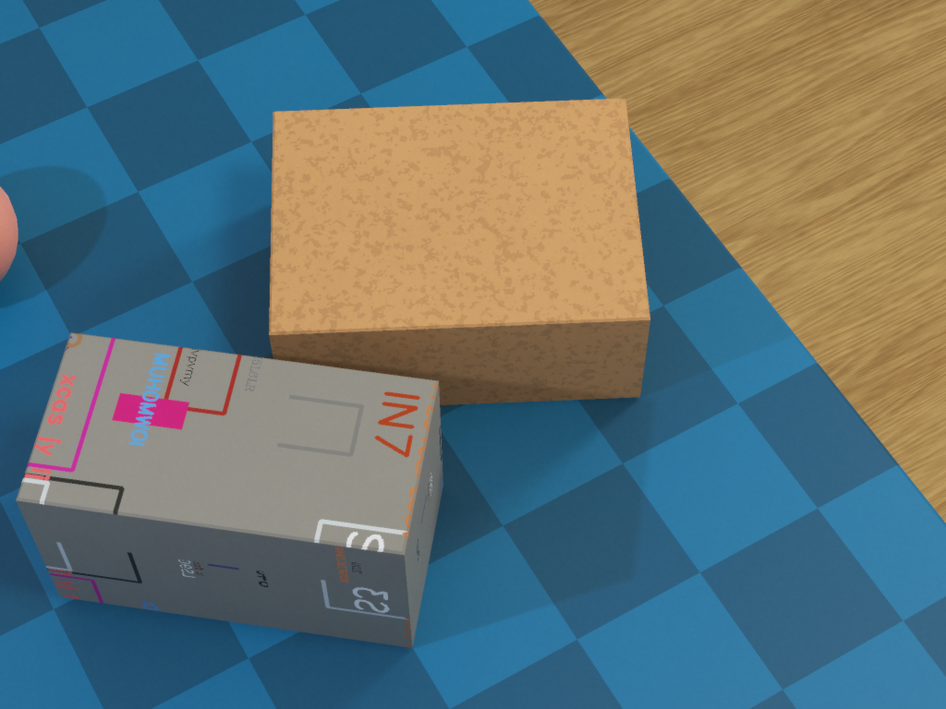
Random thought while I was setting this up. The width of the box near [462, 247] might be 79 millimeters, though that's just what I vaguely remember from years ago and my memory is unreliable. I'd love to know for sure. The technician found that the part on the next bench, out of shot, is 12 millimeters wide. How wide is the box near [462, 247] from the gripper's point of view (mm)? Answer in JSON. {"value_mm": 132}
